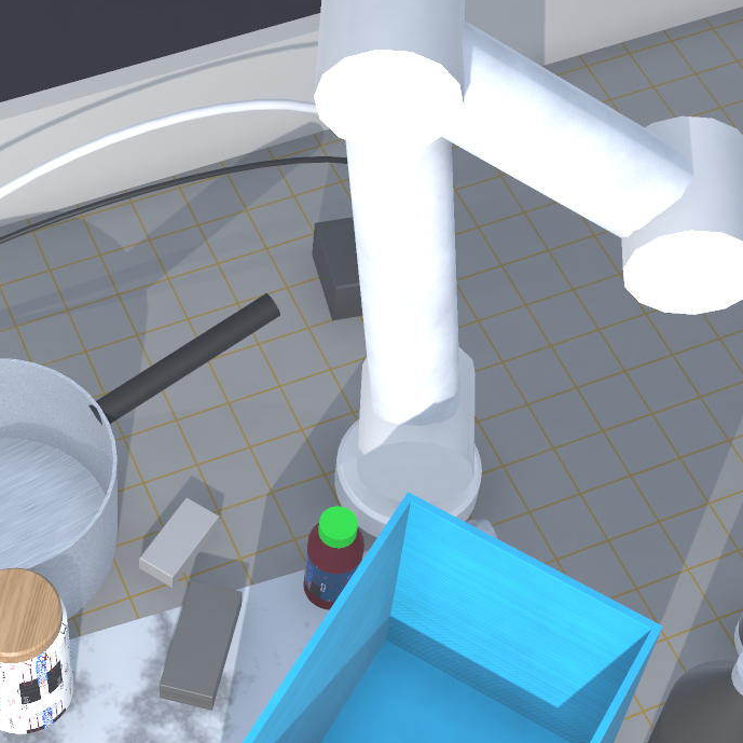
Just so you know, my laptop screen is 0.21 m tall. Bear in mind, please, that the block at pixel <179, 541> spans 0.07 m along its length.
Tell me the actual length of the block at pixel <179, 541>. Using the given value, 0.07 m.
